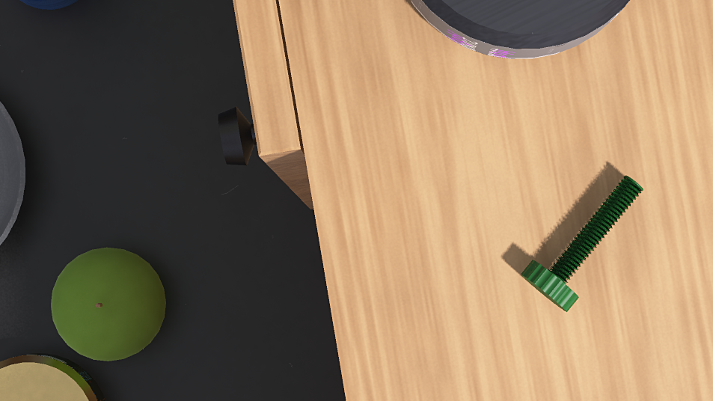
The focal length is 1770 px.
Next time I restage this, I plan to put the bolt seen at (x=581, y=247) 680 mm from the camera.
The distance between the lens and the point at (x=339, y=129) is 582 mm.
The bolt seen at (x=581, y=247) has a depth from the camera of 568 mm.
